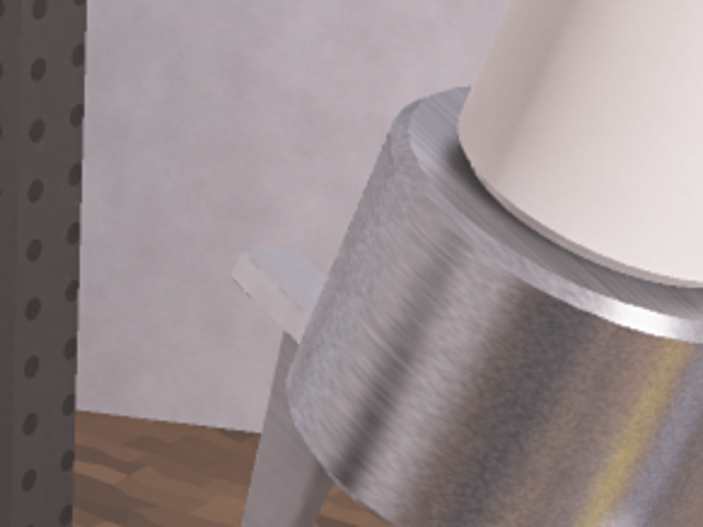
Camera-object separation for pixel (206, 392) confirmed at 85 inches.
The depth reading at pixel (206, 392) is 85 inches.
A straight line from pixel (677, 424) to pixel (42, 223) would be 61 inches long.
